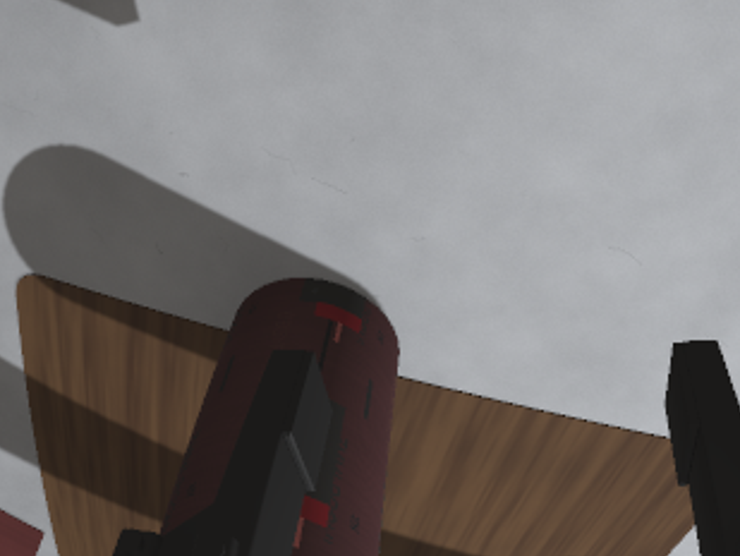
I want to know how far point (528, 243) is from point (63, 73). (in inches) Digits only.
6.8
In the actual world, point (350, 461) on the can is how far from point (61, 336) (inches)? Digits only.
6.5
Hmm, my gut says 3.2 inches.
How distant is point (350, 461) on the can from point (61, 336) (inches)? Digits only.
6.5
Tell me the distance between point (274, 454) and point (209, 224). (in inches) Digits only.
6.1
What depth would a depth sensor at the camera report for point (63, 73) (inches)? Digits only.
9.4
